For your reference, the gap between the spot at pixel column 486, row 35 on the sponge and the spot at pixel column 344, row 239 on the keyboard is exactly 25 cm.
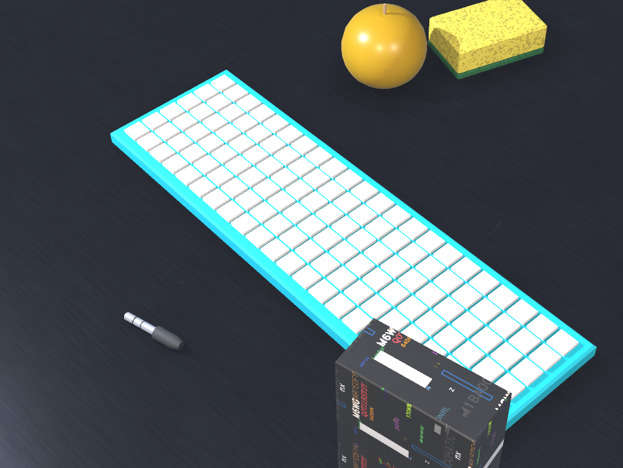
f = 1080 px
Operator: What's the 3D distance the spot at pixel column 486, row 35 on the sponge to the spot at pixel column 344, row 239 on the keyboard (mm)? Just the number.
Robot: 250
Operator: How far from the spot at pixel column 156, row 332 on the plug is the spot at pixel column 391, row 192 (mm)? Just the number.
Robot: 209
